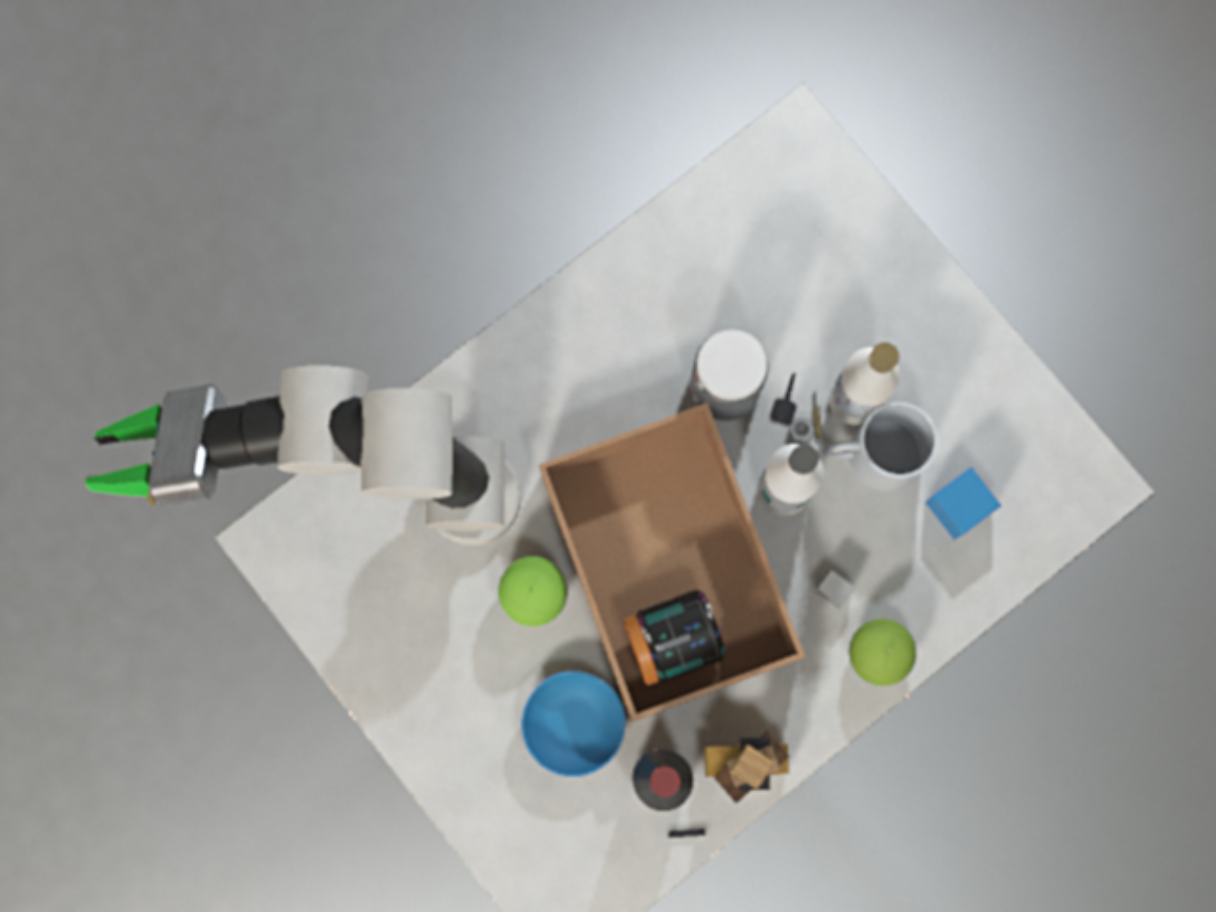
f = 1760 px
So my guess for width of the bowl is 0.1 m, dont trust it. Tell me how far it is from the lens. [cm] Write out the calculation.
True size ≈ 11.4 cm
Edge pixels: (521, 723), (624, 723)
Size in pixels = 624 − 521 = 103 px
Depth = focal length × true size ÷ size in pixels = 1760 × 11.4 ÷ 103 = 194.8 cm
